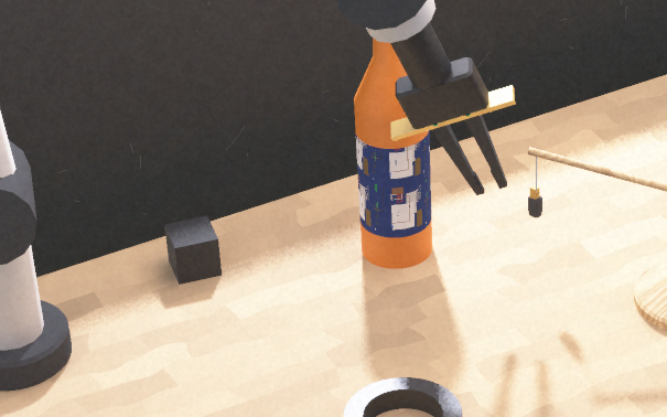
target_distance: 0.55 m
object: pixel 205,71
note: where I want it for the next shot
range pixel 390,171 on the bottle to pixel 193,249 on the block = 0.22 m.
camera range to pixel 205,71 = 2.35 m.
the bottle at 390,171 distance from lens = 2.16 m.
